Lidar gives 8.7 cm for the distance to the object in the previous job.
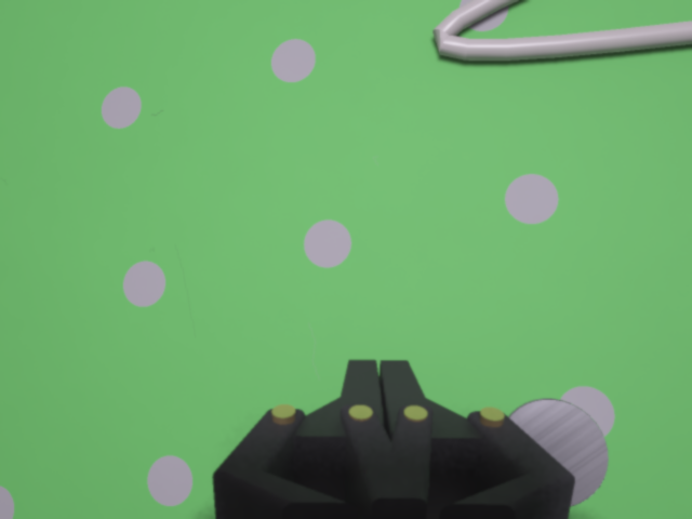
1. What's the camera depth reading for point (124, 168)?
Approximately 16 cm.
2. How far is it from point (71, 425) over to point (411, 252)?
Approximately 11.1 cm.
